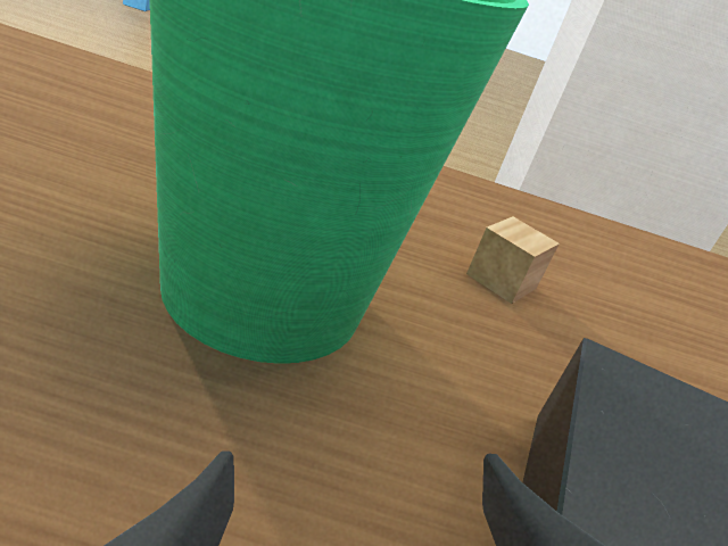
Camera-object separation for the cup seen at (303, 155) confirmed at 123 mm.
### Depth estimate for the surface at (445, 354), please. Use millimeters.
185 mm

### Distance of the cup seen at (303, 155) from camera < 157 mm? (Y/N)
Y

